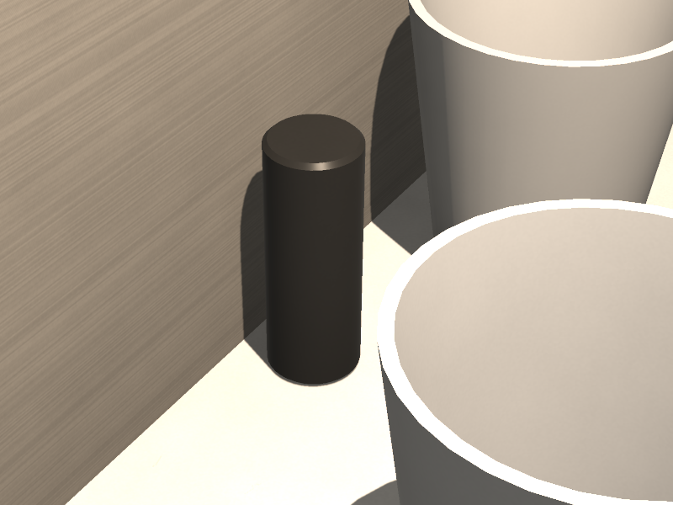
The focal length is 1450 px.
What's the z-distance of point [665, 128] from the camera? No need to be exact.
15 inches
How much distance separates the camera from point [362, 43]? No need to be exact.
16 inches
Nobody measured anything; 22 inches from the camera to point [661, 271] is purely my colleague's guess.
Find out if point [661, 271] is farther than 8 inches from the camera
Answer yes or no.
yes
